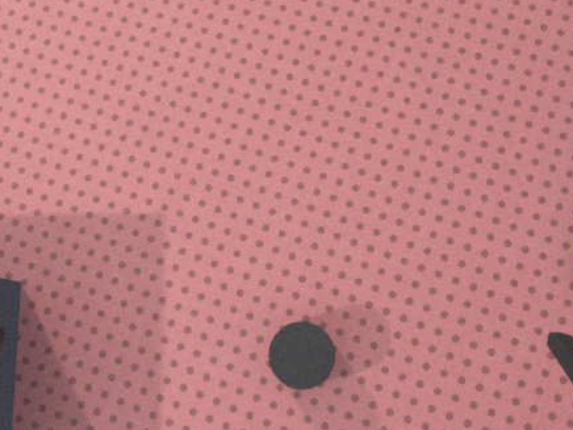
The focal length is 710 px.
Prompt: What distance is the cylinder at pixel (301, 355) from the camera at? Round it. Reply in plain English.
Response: I'd estimate 34 cm.

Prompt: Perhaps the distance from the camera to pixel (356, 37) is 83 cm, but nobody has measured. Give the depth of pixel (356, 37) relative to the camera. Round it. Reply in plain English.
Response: I'd estimate 39 cm.

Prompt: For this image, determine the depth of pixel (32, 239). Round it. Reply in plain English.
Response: Maybe 37 cm.

